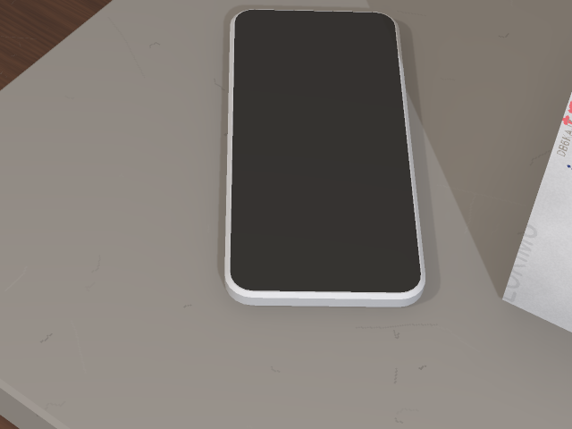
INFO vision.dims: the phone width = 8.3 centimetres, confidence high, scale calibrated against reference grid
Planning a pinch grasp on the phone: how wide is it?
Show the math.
Physical size = 8.3 cm (from the question)
So the width is 8.3 cm.
